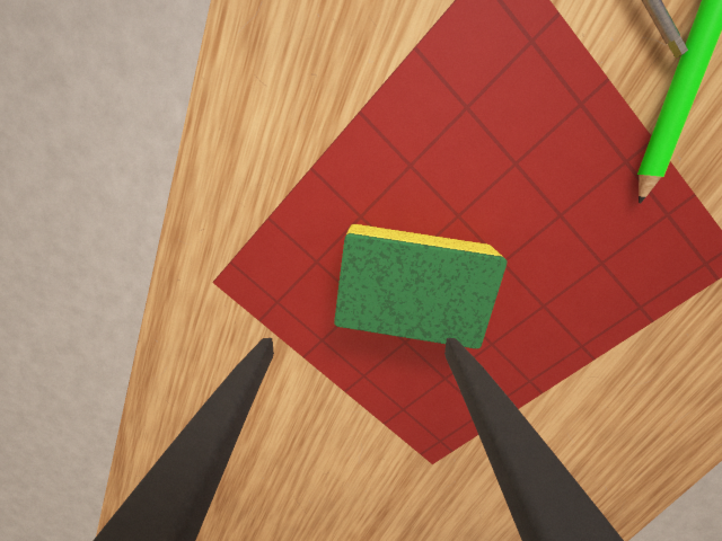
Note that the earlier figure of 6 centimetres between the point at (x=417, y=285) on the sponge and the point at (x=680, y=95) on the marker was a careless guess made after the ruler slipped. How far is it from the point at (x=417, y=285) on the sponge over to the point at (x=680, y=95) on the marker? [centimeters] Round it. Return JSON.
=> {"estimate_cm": 19}
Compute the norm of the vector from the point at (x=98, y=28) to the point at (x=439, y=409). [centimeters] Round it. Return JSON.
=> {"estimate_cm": 144}
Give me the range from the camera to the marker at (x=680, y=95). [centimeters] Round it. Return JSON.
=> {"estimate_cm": 19}
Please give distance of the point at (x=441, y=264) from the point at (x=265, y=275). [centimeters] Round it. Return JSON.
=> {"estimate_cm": 14}
